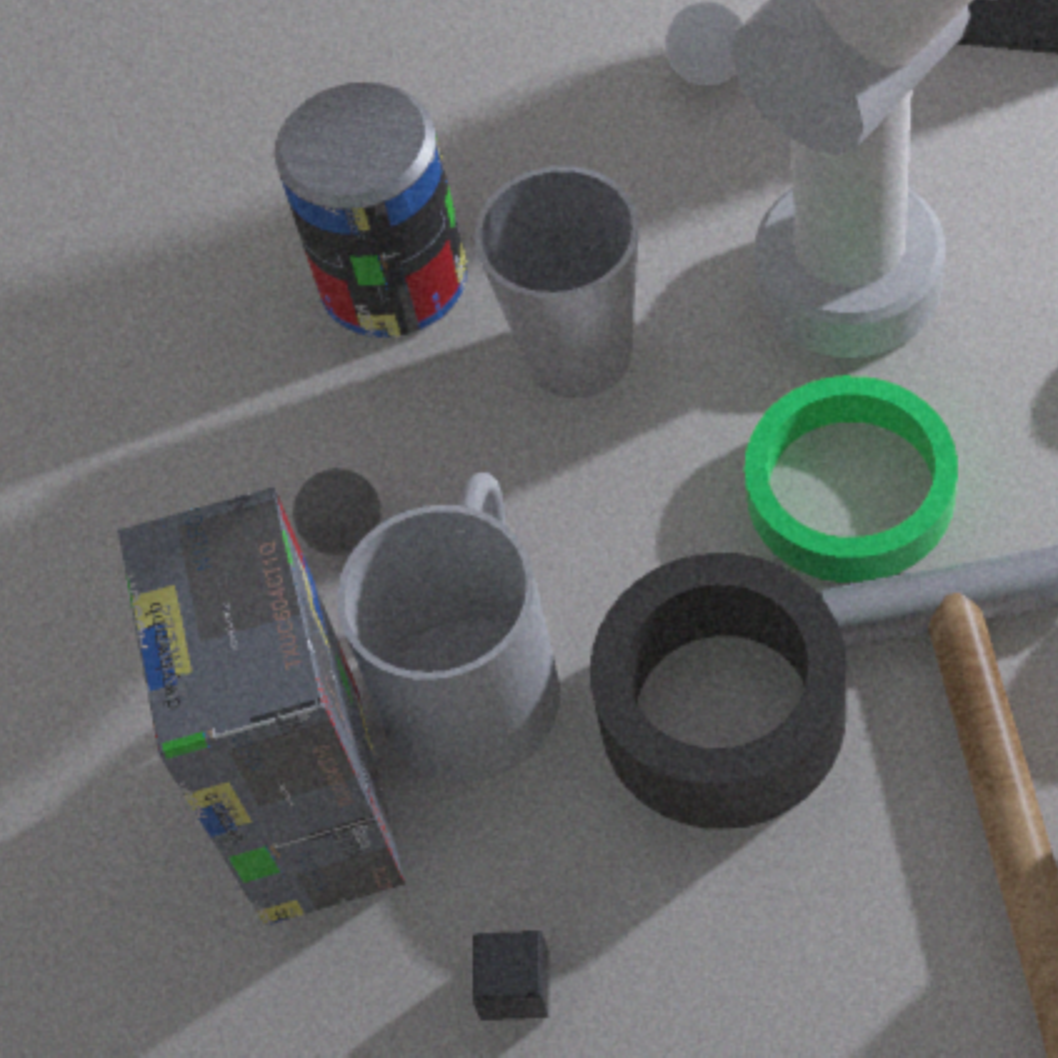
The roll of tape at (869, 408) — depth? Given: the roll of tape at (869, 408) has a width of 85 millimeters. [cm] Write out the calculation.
Real size = 8.5 cm (your figure)
Edge pixels: (746, 478), (956, 478)
Apparent size = 956 - 746 = 210 px
Focal length ≈ 2250 px
Depth = focal length * real size / apparent size = 2250 * 8.5 / 210 = 91.1 cm
